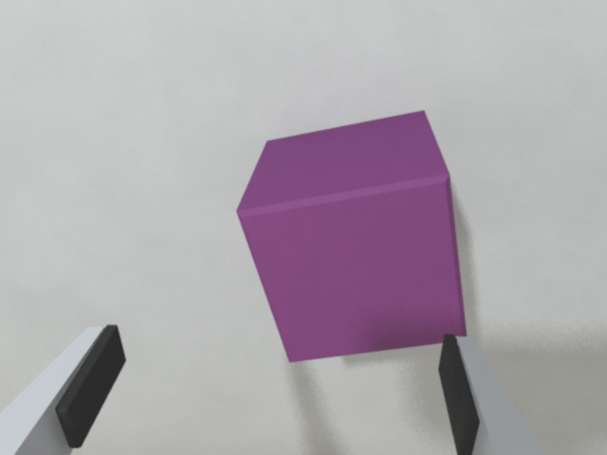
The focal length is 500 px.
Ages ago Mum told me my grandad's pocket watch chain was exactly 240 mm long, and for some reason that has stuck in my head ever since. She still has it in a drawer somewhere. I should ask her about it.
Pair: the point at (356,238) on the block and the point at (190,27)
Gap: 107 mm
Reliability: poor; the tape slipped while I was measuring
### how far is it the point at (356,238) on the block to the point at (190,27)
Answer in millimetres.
82 mm.

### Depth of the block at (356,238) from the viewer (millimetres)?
120 mm.

